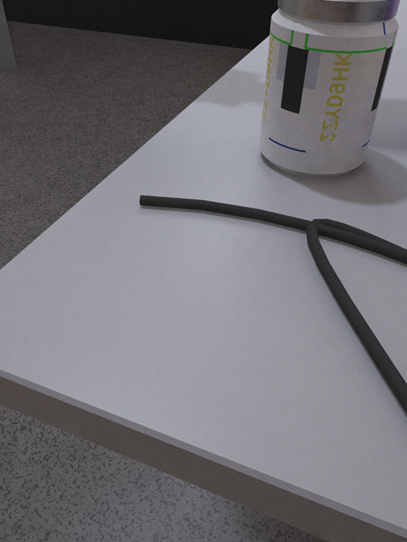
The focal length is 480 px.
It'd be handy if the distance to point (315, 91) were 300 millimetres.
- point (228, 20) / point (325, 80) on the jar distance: 3085 millimetres
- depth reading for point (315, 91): 306 millimetres
